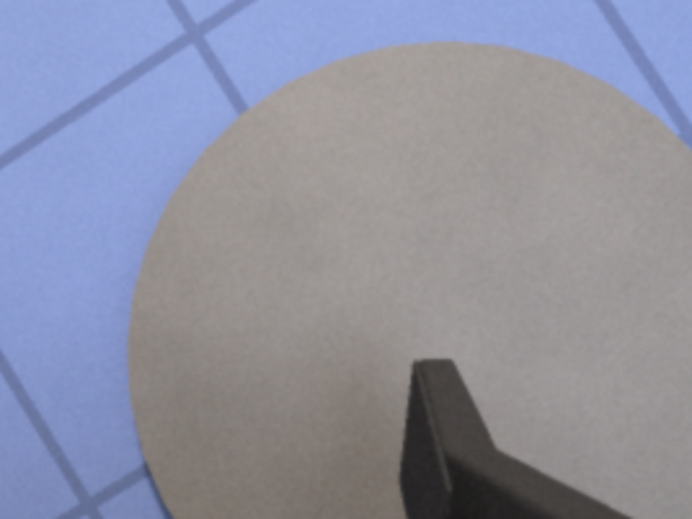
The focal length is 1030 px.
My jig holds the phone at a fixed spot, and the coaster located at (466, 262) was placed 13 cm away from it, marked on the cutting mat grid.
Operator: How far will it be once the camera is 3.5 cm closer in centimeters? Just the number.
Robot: 9.5
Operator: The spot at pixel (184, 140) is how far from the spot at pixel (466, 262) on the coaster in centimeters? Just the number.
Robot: 3.9
